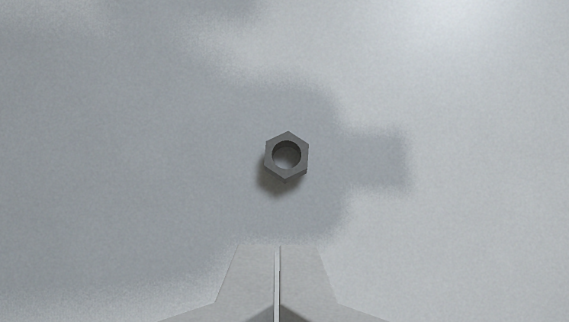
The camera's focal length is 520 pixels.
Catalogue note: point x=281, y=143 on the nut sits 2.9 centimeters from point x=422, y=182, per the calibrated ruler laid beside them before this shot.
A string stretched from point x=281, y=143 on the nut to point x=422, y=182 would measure 2.9 centimeters.
